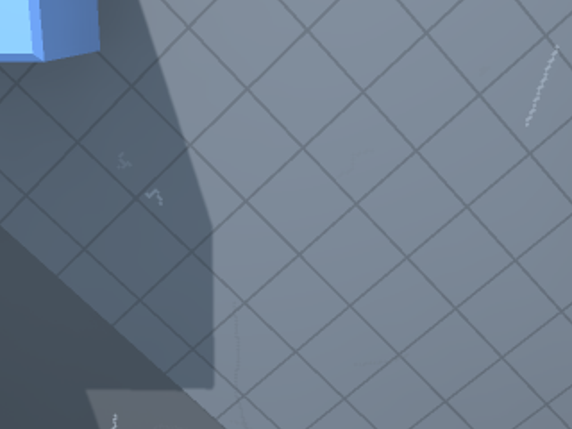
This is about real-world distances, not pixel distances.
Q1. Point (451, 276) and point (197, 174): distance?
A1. approximately 4.8 cm

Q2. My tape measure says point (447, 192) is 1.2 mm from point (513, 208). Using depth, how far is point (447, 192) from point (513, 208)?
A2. That 1.2 mm doesn't fit this picture. I'd estimate 1.2 cm.

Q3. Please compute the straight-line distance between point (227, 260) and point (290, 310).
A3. approximately 1.5 cm

